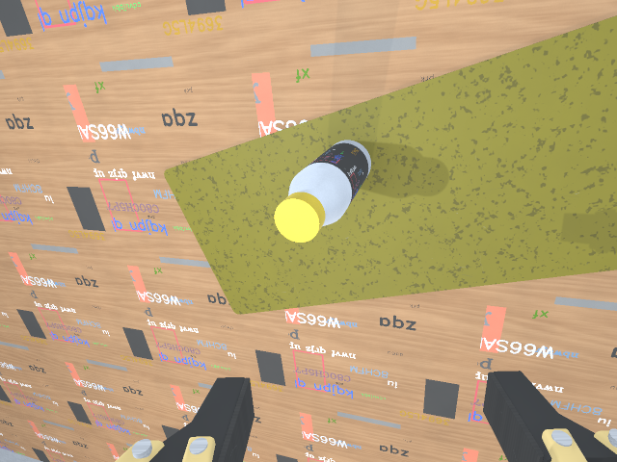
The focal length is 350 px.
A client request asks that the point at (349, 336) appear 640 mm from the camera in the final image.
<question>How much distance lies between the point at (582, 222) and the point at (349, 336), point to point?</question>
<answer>279 mm</answer>
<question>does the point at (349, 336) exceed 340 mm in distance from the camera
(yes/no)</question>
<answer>yes</answer>
